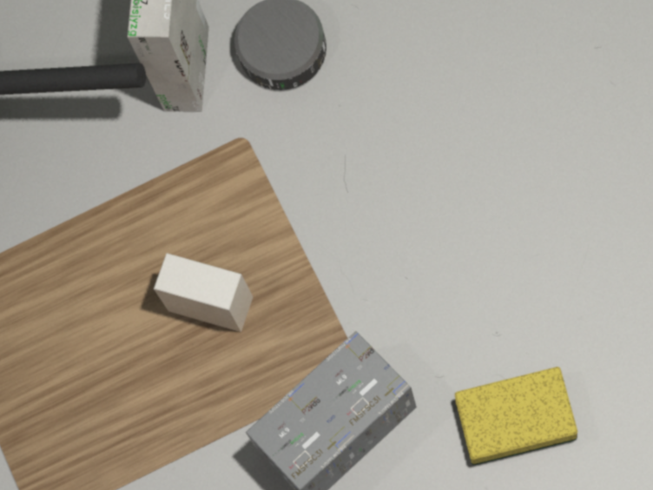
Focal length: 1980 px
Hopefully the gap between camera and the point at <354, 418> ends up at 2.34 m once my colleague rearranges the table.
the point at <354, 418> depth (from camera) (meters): 1.7
